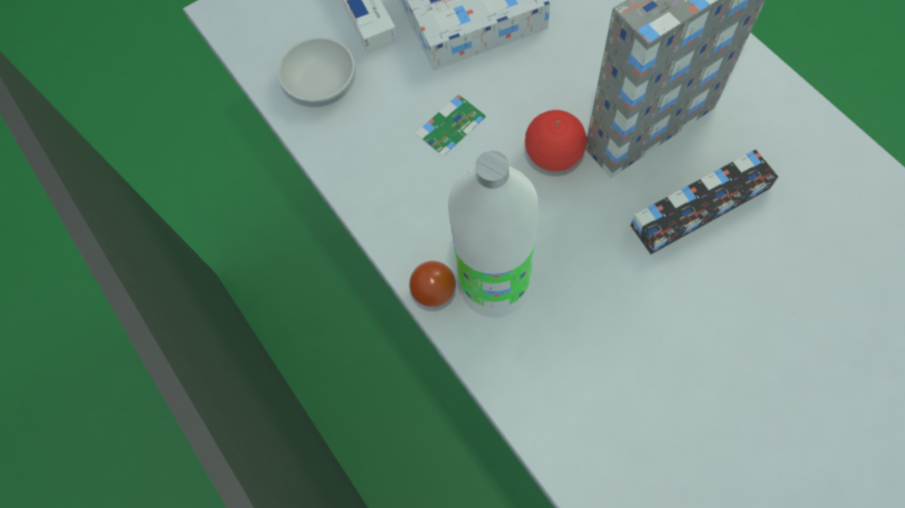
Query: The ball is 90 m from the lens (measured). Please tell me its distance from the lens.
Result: That 90 m doesn't fit this picture. I'd estimate 90 centimeters.
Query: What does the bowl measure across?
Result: approx. 10.4 centimeters
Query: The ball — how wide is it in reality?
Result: approx. 5.5 centimeters
